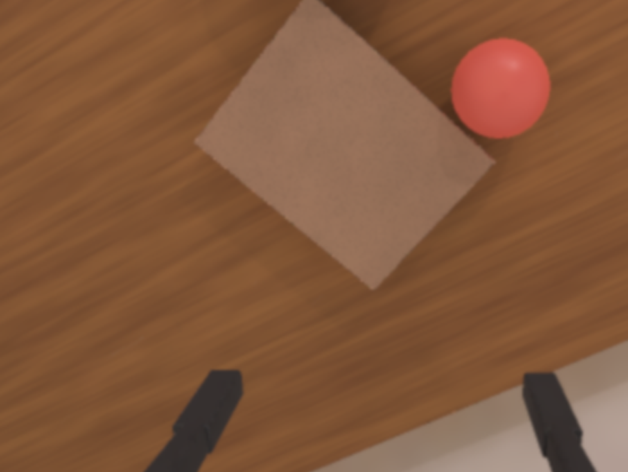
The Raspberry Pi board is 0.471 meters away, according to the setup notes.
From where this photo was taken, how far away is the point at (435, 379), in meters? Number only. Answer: 0.292
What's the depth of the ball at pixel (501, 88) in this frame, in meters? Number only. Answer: 0.192
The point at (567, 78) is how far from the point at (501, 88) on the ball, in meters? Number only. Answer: 0.061
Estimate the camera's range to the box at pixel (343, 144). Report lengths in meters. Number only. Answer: 0.238
